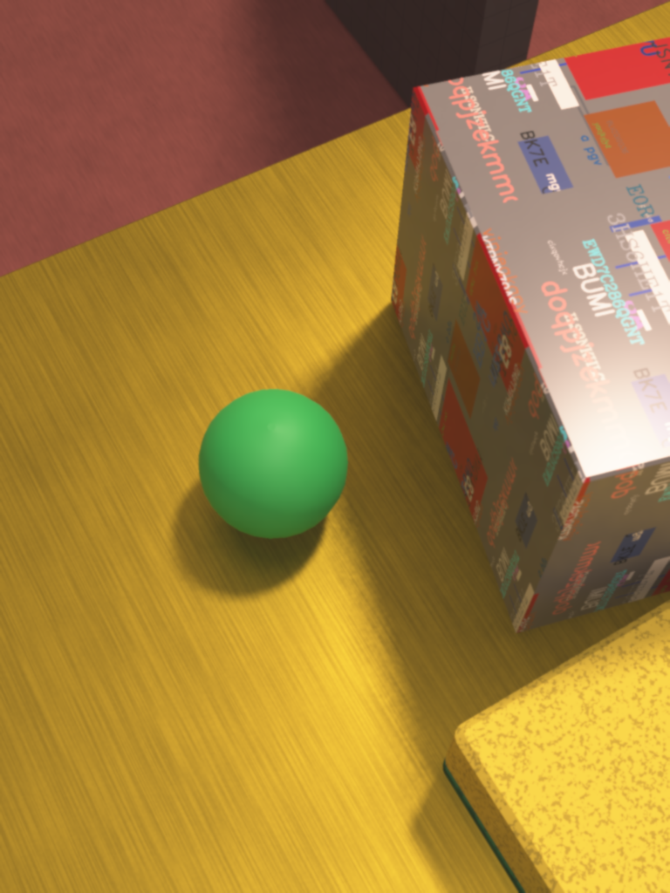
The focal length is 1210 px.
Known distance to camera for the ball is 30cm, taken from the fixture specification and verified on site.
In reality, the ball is 4cm wide.
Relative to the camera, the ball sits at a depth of 30cm.
